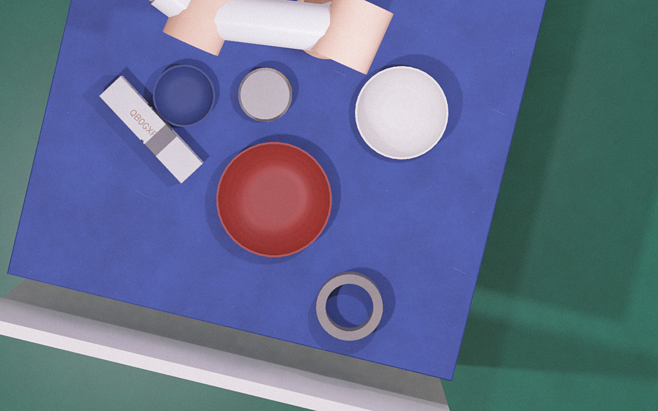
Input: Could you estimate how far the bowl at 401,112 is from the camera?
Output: 3.66 m
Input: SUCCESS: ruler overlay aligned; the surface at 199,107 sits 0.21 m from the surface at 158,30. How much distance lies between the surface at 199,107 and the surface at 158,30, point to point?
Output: 0.21 m
